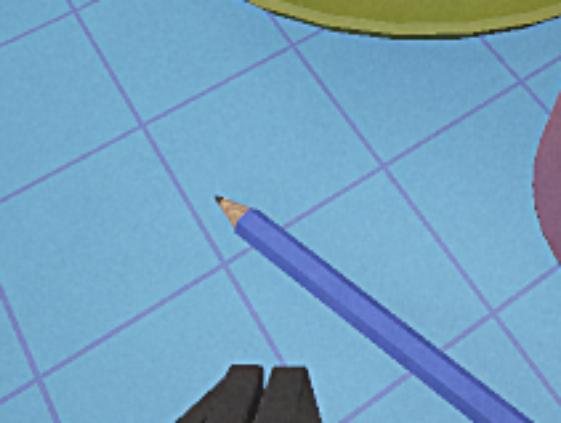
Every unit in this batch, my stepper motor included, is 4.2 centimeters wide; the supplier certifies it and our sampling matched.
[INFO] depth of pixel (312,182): 17.7 centimeters
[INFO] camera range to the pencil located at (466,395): 14.5 centimeters
